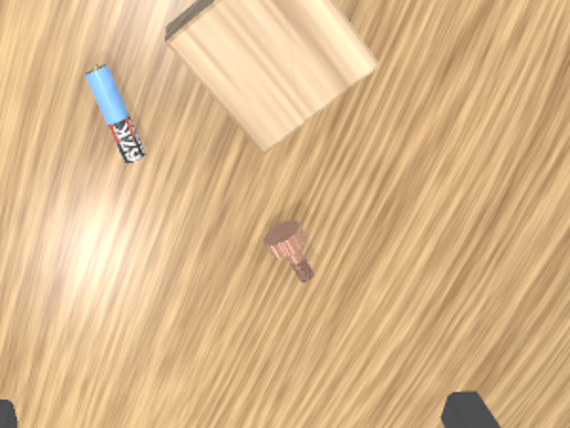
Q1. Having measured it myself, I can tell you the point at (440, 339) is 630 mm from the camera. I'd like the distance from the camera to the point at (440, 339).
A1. 630 mm

